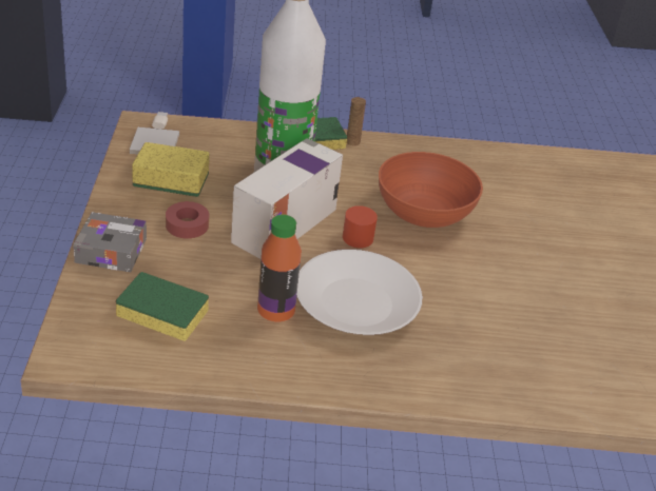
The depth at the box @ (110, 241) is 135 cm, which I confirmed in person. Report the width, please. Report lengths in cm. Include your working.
Depth: about 135.0 cm (from the question)
Edge pixels: (78, 236), (141, 247)
Size in pixels = sqrt((141 - 78)^2 + (247 - 236)^2) = 64 px
Focal length: about 930 px
Actual size = depth * size in pixels / focal length = 135.0 * 64 / 930 = 9.3 cm
